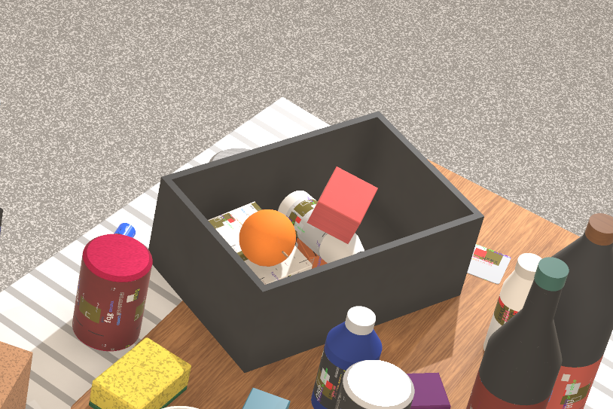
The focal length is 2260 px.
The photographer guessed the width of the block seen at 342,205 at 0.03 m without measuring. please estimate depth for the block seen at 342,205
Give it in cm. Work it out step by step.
Actual size ≈ 5.1 cm
Edges: (322, 194), (363, 216)
Size in the image = √((363 - 322)² + (216 - 194)²) = 47 px
Distance = focal length × actual size / size in the image = 2260 × 5.1 / 47 = 245.2 cm
